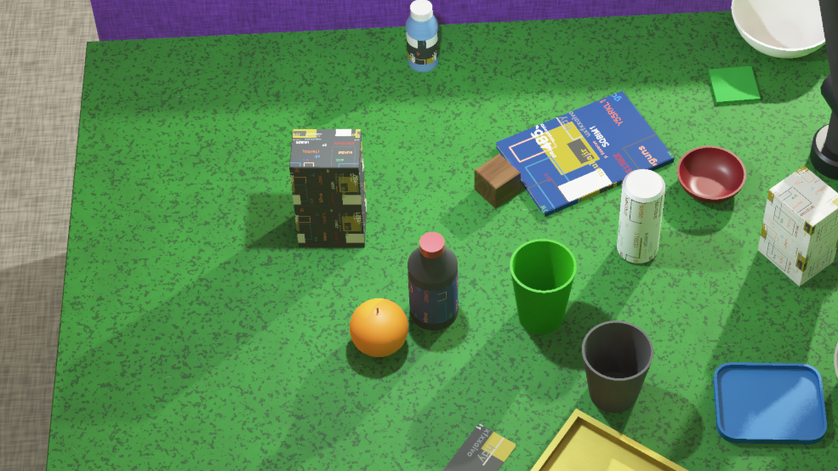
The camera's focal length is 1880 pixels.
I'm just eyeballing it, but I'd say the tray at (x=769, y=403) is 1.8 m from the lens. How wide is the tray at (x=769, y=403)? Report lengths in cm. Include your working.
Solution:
Distance ≈ 226.6 cm
Edges: (714, 402), (823, 404)
Apparent span = √((823 - 714)² + (404 - 402)²) = 109 px
Actual span = distance × apparent span / focal length = 226.6 × 109 / 1880 = 13.1 cm
